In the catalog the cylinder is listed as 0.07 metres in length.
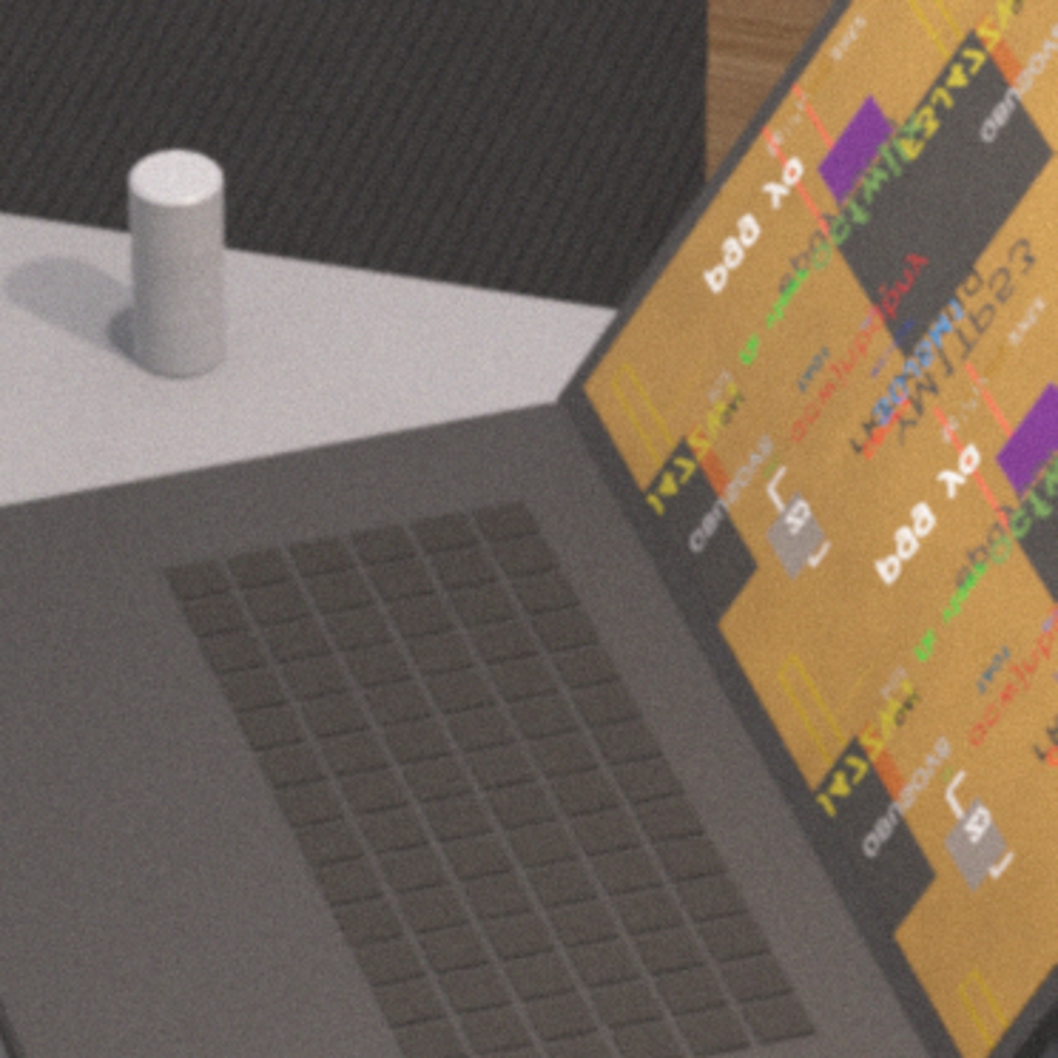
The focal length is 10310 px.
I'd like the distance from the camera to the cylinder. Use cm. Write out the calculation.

True size = 7.0 cm (given)
Opposite edges: (174, 151), (180, 376)
Size in the image = √((180 - 174)² + (376 - 151)²) = 225 px
Depth = focal length × true size / size in the image = 10310 × 7.0 / 225 = 320.8 cm
